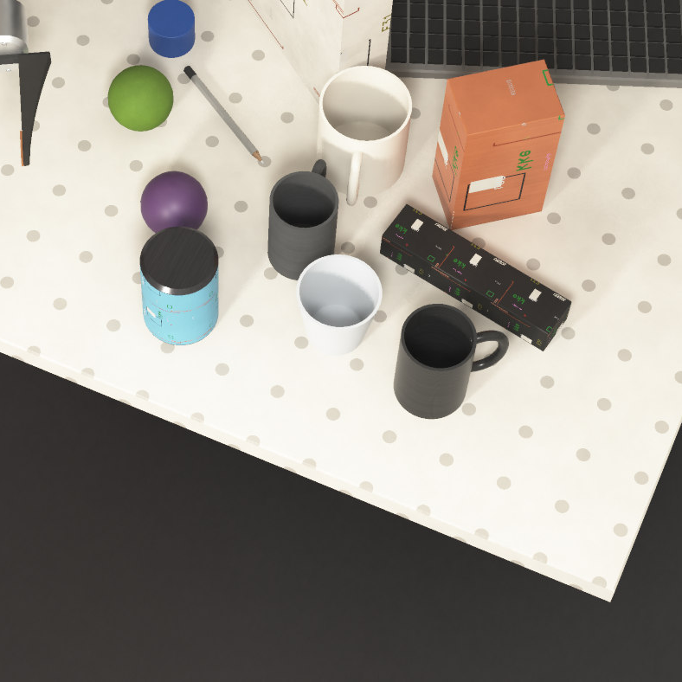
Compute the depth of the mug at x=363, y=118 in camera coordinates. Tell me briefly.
Around 7.6 feet.

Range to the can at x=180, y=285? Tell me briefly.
Around 6.9 feet.

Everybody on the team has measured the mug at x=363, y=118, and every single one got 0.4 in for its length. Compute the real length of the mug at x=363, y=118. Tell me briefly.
About 0.4 feet, going by the photo. Is 0.4 in a typo?

